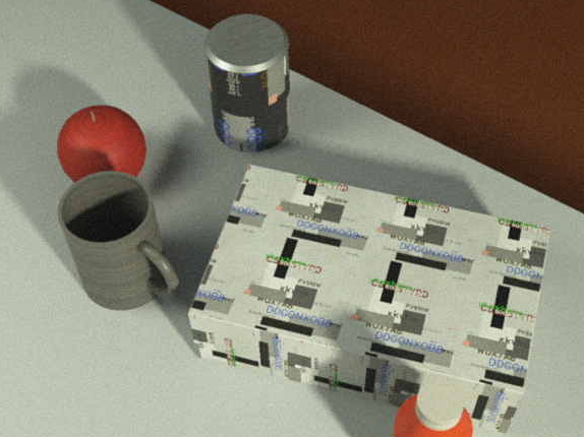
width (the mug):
7.1cm
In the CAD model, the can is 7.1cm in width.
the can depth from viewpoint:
79.4cm
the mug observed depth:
72.2cm
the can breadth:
7.1cm
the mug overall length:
11.5cm
